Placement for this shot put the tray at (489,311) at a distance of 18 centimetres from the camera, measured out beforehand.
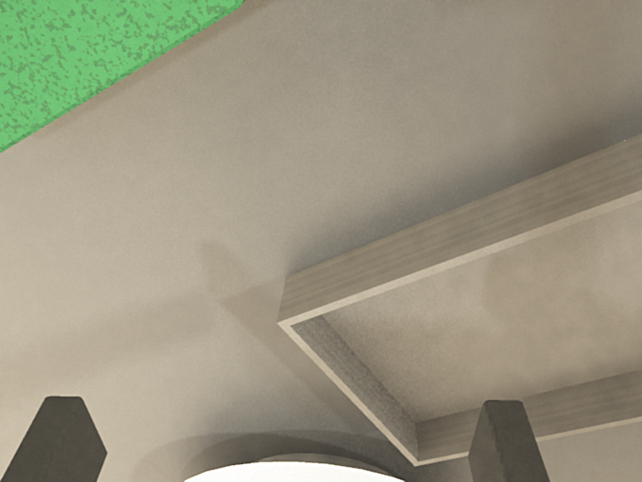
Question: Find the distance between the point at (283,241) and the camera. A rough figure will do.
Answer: The depth is 17 centimetres.

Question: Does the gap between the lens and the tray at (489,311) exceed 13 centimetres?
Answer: Yes

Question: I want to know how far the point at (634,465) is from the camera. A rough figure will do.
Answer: 24 centimetres.

